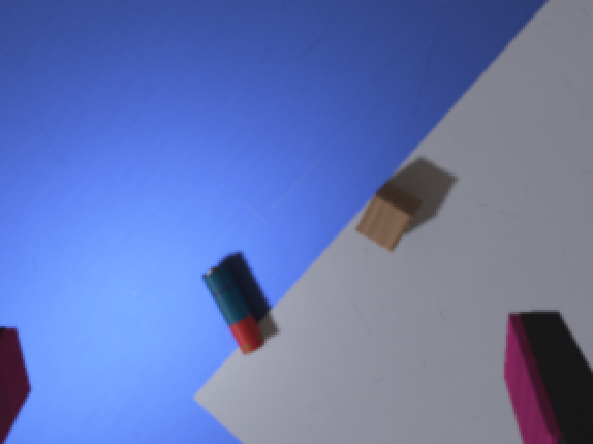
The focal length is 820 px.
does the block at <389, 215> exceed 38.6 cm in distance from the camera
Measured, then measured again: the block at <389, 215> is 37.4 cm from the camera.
nope
